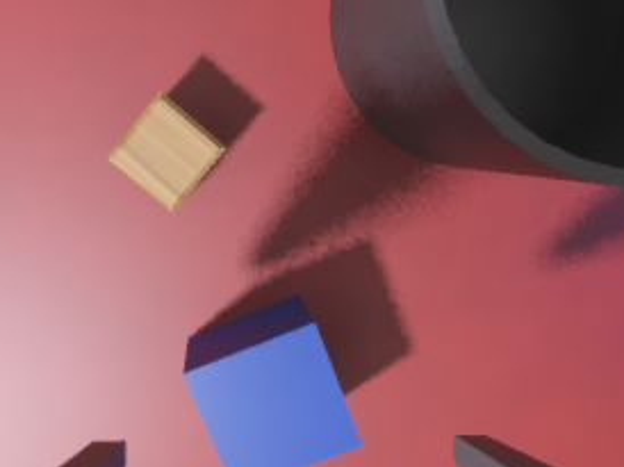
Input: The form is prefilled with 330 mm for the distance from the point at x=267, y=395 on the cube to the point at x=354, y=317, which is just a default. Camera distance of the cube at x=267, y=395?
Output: About 186 mm
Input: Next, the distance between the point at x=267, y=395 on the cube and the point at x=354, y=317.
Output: About 47 mm
